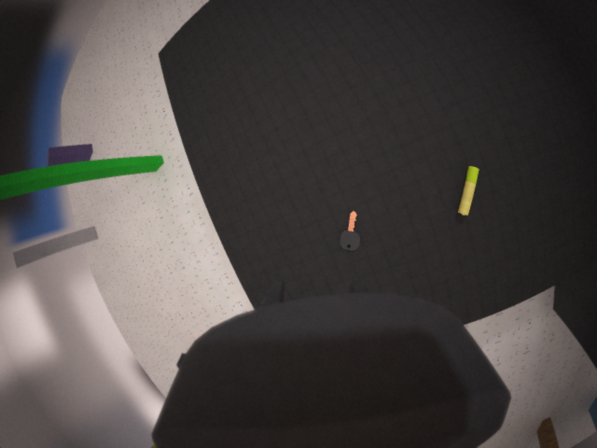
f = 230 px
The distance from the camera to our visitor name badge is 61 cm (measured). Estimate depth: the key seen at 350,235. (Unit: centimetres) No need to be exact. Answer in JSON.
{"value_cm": 23}

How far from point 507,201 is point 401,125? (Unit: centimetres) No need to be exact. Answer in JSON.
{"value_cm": 13}

